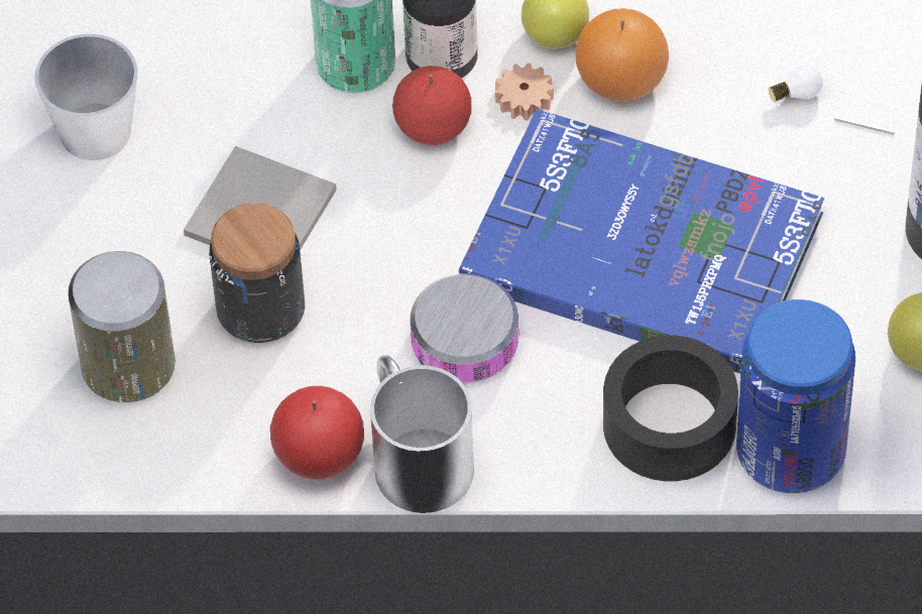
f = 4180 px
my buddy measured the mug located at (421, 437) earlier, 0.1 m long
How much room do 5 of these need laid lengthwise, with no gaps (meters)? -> Going by the figure you gave, it's 0.5 m.
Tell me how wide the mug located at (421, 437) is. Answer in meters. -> Measured across, the mug located at (421, 437) comes to 0.06 m.
